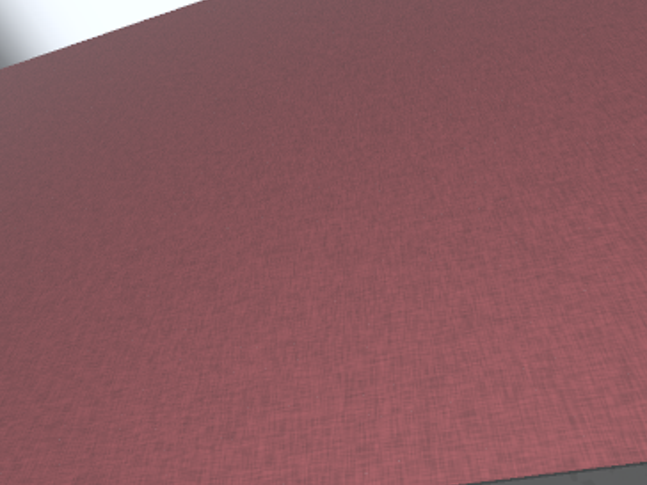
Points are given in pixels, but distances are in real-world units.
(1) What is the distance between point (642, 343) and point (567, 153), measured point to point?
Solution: About 70.6 cm
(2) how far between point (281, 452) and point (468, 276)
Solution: About 64.7 cm
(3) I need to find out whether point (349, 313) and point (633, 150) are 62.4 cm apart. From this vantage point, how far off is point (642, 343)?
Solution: About 114.9 cm
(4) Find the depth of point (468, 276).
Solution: About 143.8 cm
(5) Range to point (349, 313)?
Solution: About 148.2 cm
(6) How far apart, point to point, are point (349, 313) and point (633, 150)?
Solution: About 96.6 cm
